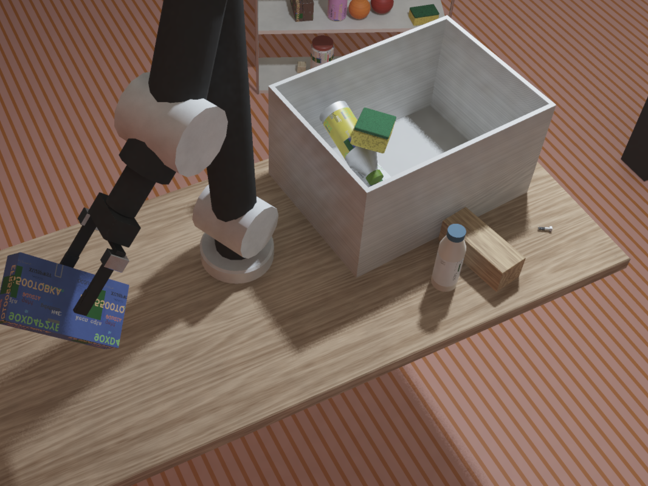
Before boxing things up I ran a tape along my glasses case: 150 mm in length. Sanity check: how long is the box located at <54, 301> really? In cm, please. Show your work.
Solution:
Depth ~ 119.4 cm
Edges: (1, 286), (123, 315)
Apparent span = sqrt((123 - 1)**2 + (315 - 286)**2) = 125 px
Focal length ~ 870 px
Actual span = depth * apparent span / focal length = 119.4 * 125 / 870 = 17.2 cm
